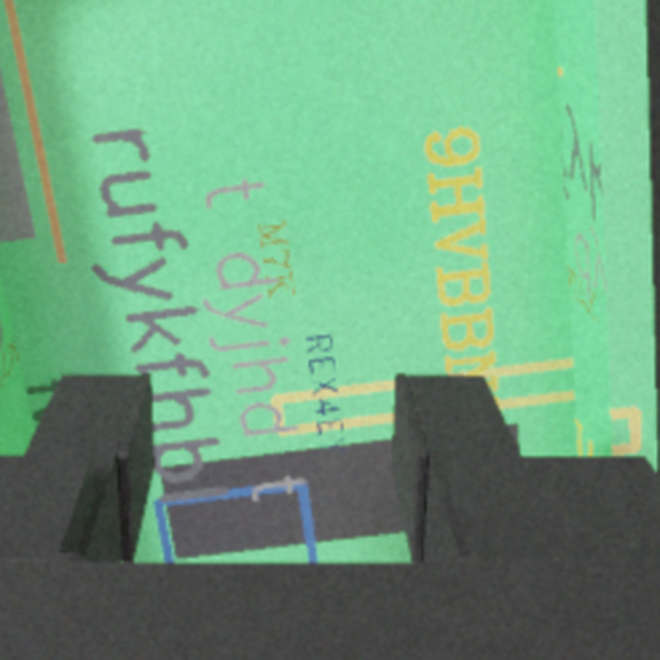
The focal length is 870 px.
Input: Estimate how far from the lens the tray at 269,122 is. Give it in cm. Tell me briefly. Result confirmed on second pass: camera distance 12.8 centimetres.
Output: Relative to the camera, the tray at 269,122 sits at a depth of 12.8 cm.
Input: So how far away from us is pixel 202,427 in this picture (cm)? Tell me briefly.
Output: Seen from the camera, pixel 202,427 lies at a depth of 14.9 cm.
